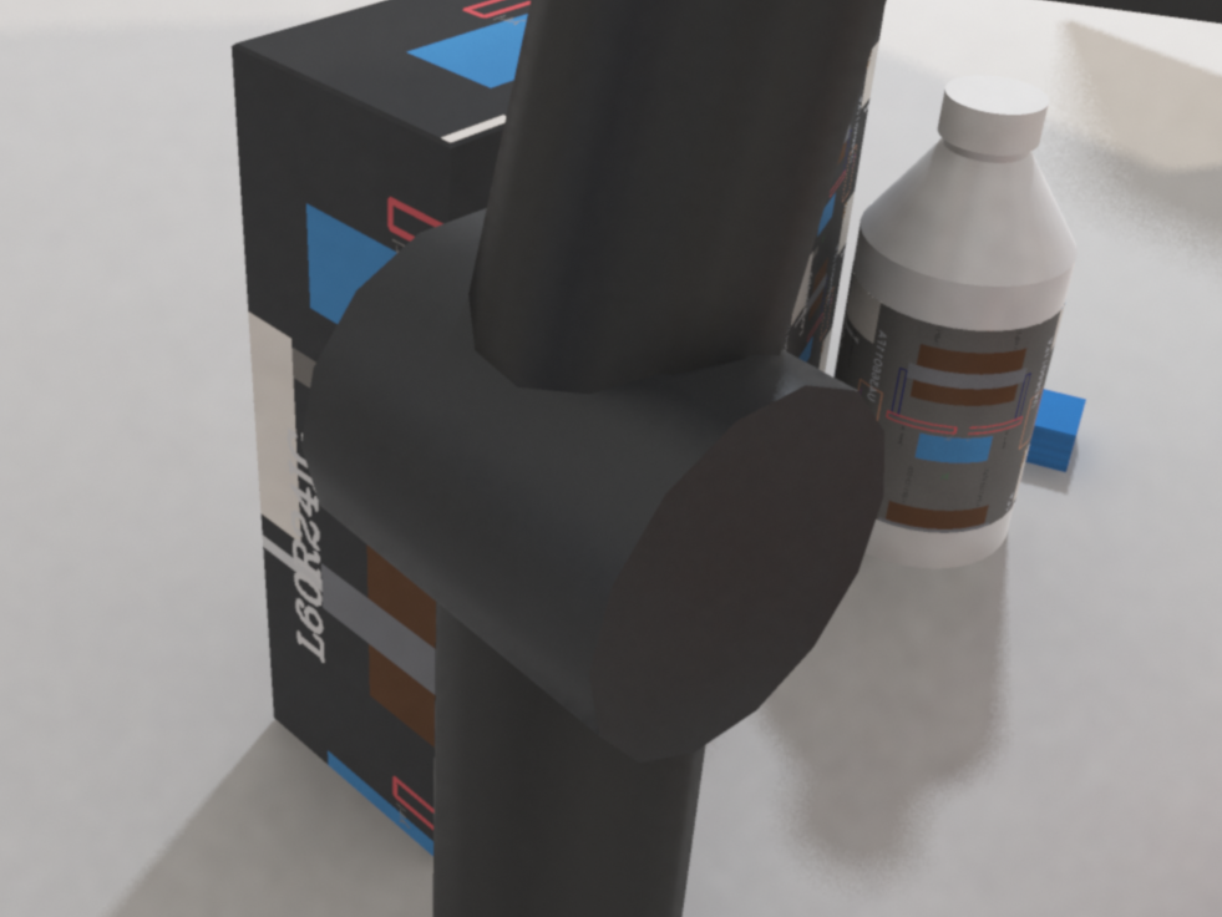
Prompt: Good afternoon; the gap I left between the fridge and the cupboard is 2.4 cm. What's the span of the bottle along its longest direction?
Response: It's about 16.1 cm long.

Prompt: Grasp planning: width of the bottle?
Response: Around 6.4 cm across.

